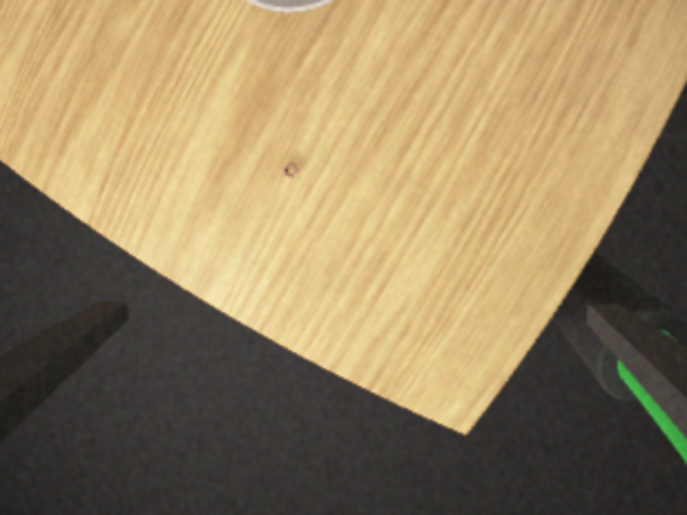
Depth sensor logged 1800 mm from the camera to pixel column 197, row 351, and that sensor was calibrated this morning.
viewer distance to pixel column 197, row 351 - 1800 mm
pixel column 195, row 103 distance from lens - 473 mm
